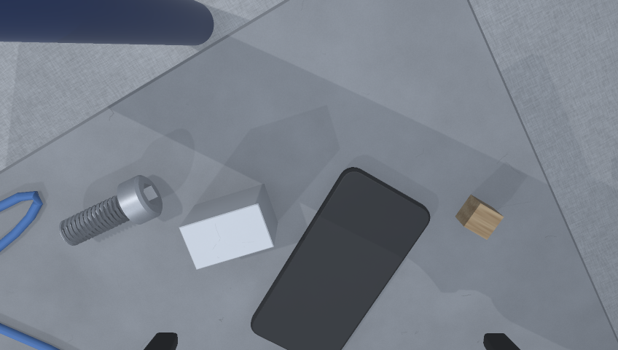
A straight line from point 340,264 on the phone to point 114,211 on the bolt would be 0.159m long.
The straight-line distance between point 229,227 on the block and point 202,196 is 0.052m.
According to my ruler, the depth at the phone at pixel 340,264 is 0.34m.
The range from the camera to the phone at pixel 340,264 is 0.34m.
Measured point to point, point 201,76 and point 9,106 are 0.938m apart.
